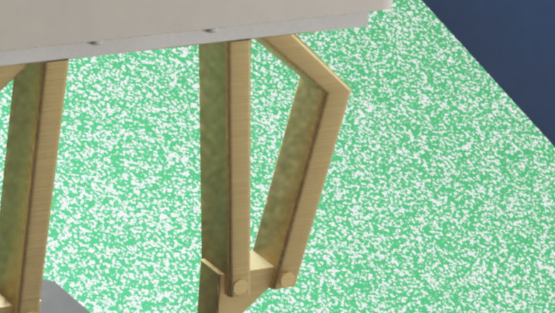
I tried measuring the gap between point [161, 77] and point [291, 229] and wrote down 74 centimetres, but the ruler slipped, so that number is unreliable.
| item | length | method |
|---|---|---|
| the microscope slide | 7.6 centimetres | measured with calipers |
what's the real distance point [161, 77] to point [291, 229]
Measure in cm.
59.6
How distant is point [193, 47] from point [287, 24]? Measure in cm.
64.3
